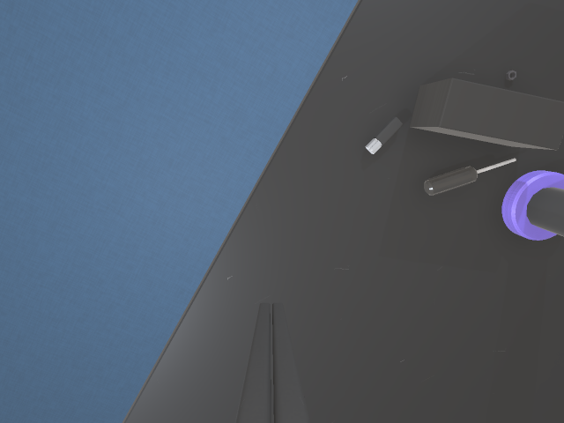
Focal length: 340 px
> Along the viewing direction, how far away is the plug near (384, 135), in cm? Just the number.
40
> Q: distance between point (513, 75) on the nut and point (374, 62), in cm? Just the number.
17
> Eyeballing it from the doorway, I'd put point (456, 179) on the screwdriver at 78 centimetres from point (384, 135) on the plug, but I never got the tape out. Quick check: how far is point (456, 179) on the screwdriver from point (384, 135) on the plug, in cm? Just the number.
10
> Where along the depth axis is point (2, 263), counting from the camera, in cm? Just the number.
129
